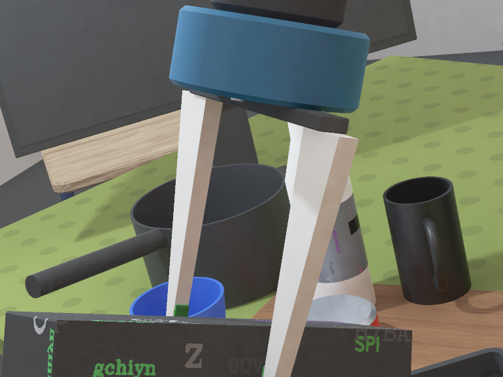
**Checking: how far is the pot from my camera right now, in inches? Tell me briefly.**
The distance between the lens and the pot is 46 inches.

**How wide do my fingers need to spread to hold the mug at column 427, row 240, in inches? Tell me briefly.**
The mug at column 427, row 240 has a width of 2.5 inches.

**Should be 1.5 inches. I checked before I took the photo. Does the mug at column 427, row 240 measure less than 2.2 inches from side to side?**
yes

